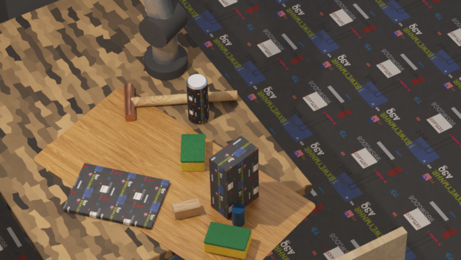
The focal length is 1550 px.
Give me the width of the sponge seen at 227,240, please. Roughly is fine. 7 centimetres.
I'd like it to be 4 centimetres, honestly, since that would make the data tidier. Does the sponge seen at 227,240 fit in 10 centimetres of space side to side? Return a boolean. True
